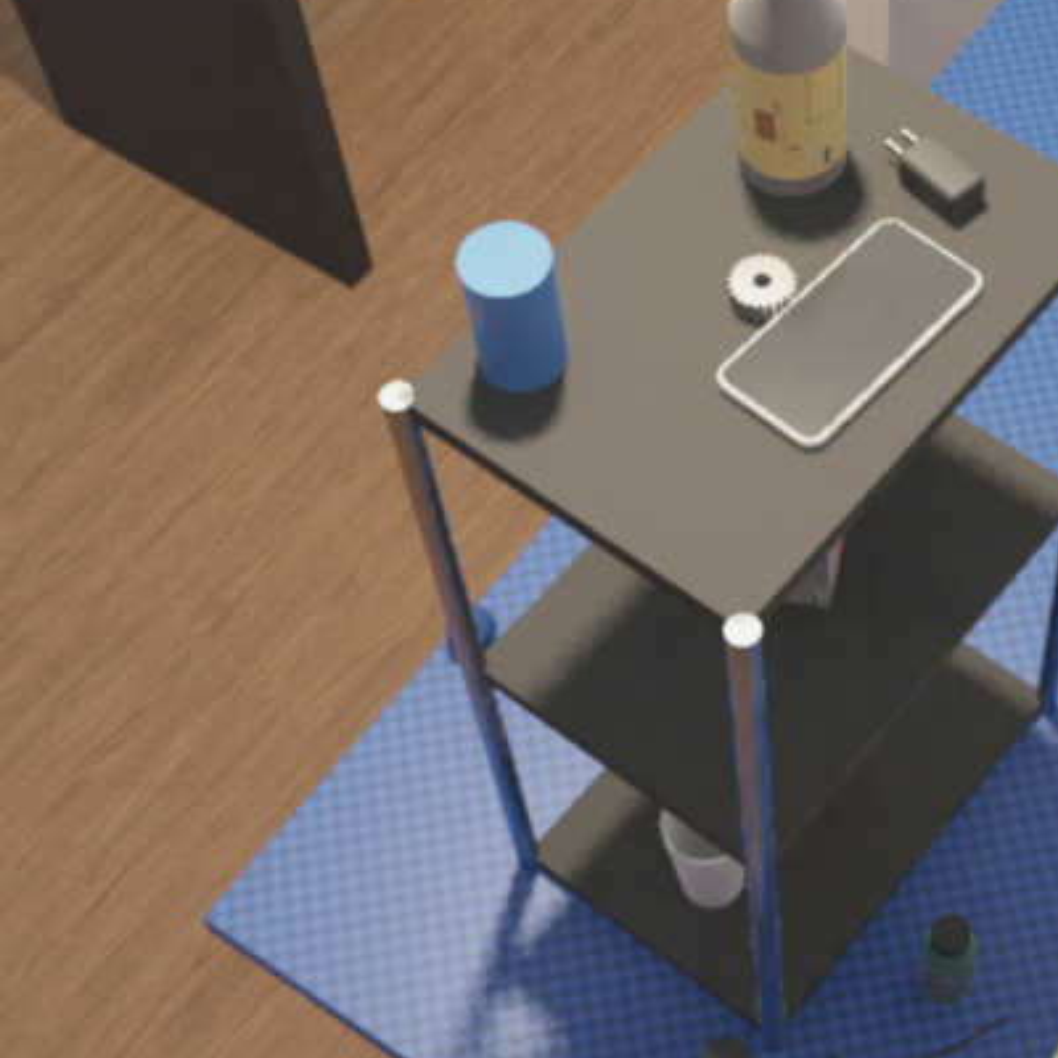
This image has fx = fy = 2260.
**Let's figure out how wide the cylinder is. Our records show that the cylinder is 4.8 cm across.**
4.8 cm

